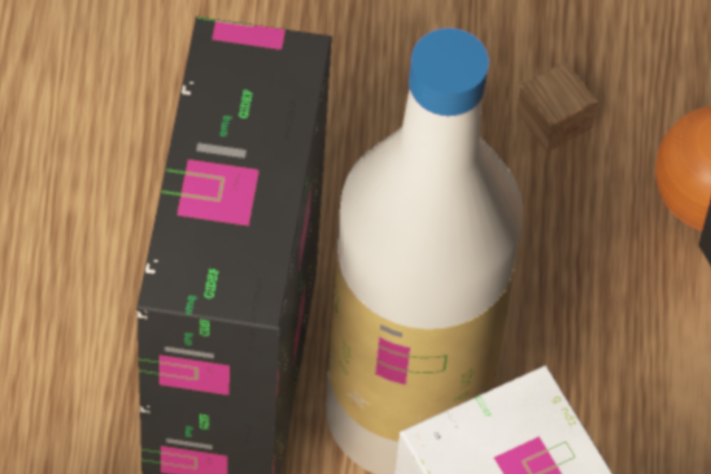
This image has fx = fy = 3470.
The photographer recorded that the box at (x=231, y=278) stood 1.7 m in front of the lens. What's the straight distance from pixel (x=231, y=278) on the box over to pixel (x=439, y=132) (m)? 0.13 m.
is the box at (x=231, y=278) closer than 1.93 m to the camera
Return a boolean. True
